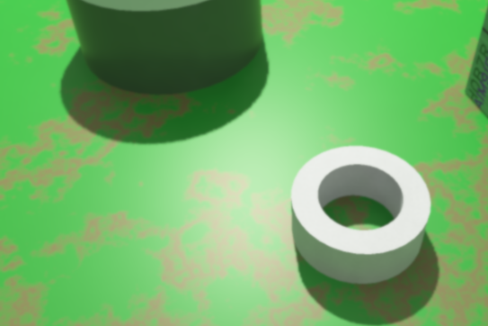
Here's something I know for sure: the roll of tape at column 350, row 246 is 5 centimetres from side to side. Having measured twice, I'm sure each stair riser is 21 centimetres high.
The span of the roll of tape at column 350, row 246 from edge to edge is 5 centimetres.
